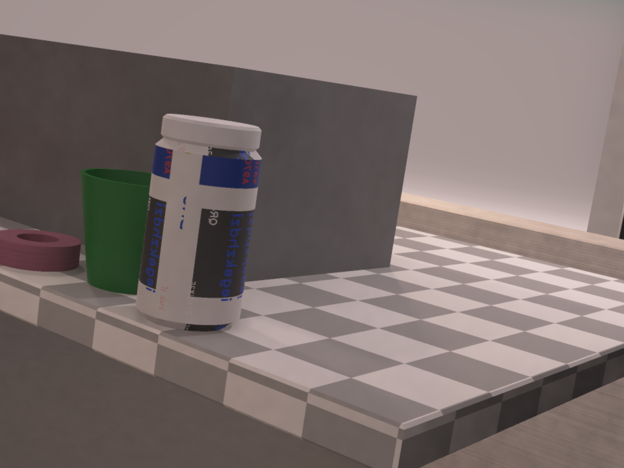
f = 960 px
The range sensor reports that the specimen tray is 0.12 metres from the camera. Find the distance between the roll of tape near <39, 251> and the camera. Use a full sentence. The distance between the lens and the roll of tape near <39, 251> is 0.709 metres.
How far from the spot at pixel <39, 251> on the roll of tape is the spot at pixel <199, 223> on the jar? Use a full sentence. As the crow flies, the spot at pixel <199, 223> on the jar to the spot at pixel <39, 251> on the roll of tape is 0.176 metres.
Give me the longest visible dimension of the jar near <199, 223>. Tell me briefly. Along its longest axis, the jar near <199, 223> measures 0.134 metres.
